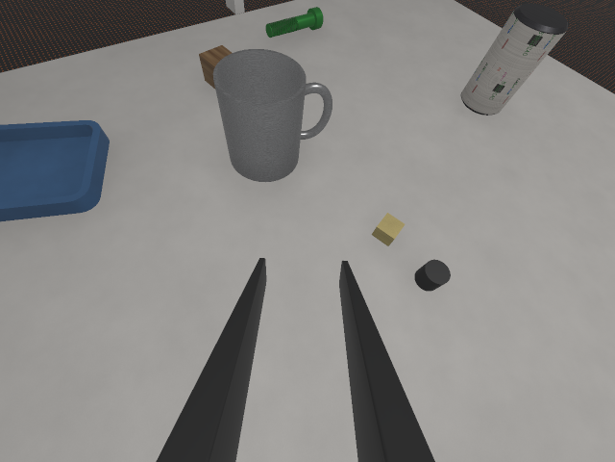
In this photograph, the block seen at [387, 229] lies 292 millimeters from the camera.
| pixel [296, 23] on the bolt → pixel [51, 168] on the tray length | 420 millimeters |
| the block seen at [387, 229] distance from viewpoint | 292 millimeters |
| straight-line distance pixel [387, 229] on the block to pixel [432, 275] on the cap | 63 millimeters |
